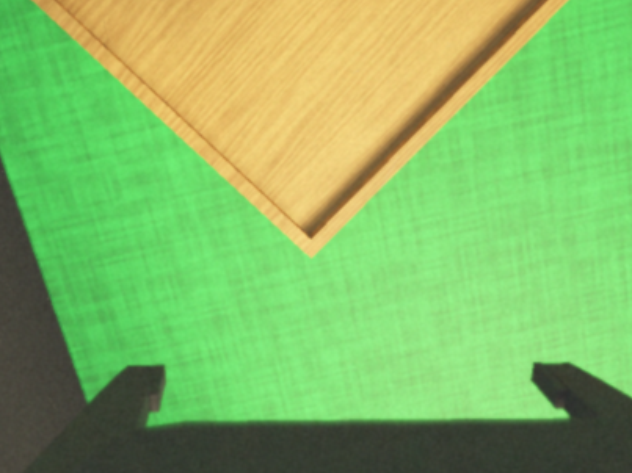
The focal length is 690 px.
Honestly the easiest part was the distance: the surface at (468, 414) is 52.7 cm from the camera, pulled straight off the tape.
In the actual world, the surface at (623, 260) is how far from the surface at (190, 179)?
Roughly 31 cm
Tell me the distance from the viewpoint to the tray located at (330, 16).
Roughly 44.6 cm
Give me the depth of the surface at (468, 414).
52.7 cm
